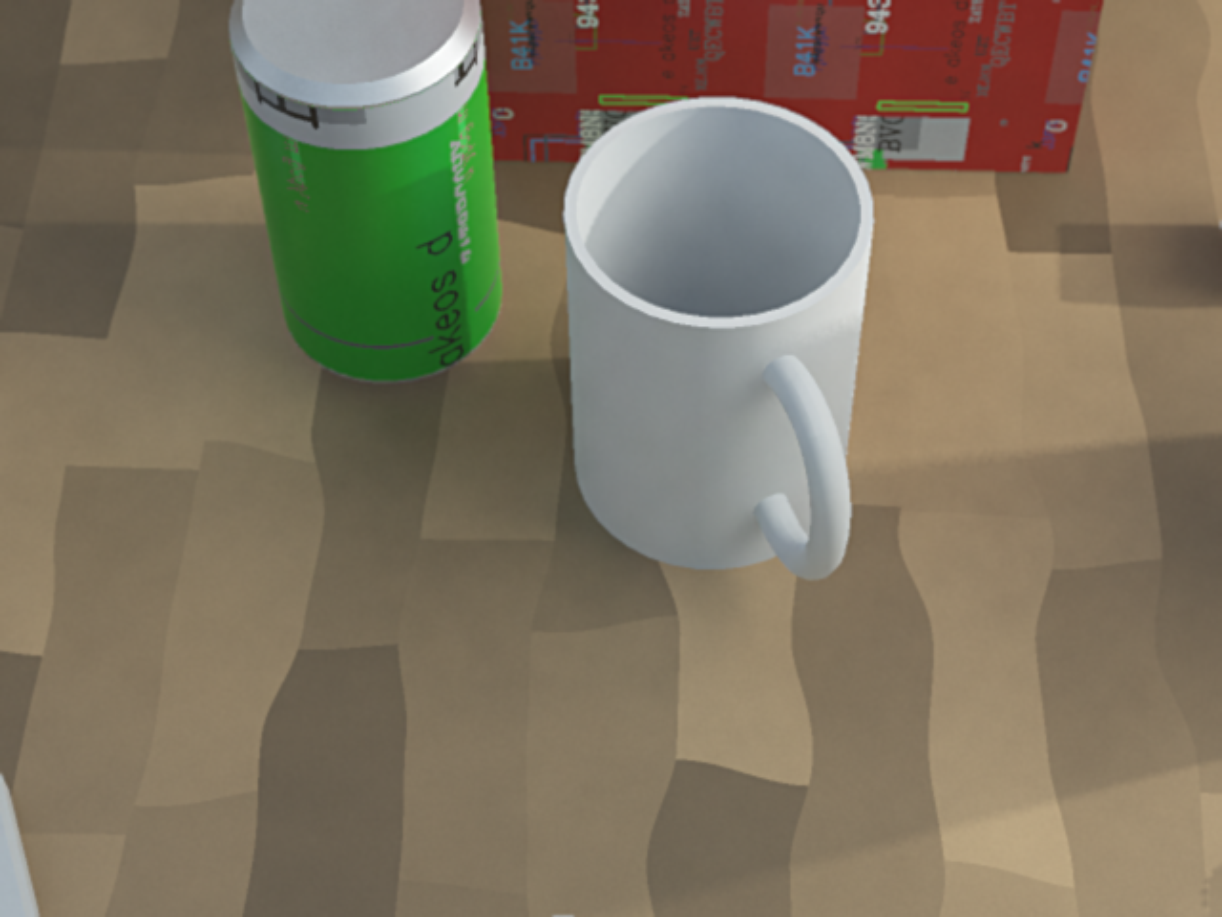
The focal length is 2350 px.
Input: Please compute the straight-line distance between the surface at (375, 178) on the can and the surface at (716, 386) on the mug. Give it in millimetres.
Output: 110 mm.
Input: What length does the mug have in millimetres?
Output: 130 mm.
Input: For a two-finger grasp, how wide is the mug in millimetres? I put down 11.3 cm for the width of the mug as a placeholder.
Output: 75 mm.
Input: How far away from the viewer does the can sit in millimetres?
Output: 621 mm.
